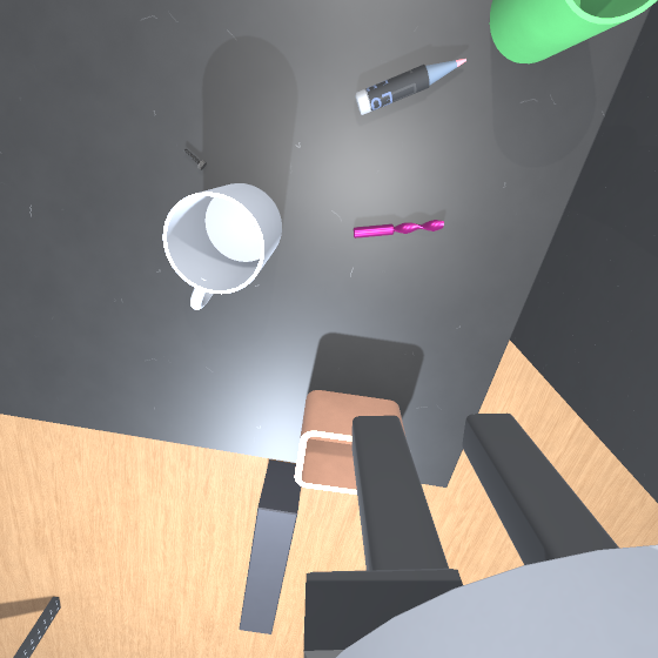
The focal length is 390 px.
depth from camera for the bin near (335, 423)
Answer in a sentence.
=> It's 416 mm away.
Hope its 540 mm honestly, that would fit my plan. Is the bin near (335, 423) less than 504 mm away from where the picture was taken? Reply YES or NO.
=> YES
